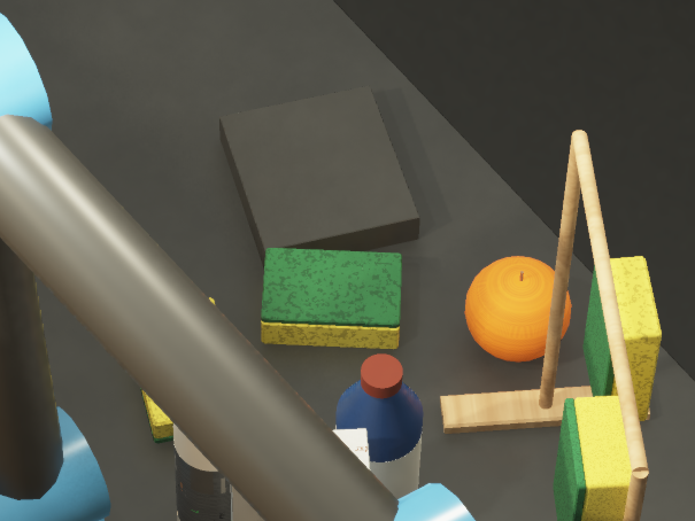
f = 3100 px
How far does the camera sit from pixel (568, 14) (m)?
3.67
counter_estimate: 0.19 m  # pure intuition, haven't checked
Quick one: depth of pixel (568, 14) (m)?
3.67
